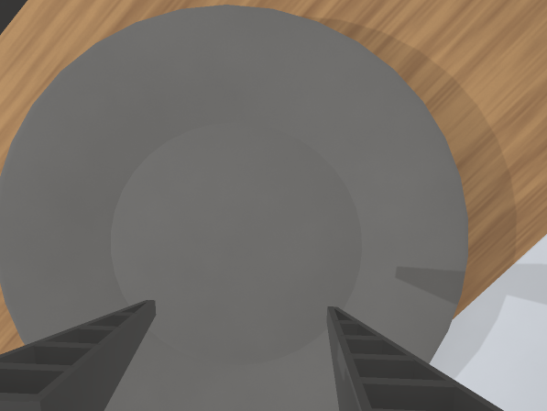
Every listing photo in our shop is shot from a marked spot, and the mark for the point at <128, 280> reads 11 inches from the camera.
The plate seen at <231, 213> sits 11 inches from the camera.
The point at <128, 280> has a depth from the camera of 11 inches.
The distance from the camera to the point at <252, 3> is 10 inches.
